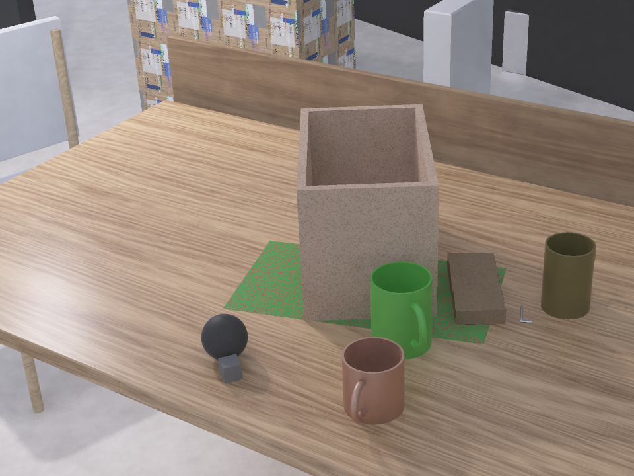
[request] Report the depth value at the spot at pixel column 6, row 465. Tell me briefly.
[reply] About 2.53 m from the camera.
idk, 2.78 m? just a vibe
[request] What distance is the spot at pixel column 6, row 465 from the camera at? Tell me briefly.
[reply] I'd estimate 2.53 m.
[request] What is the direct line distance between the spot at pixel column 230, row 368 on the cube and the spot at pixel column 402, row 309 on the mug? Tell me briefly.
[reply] 0.25 m
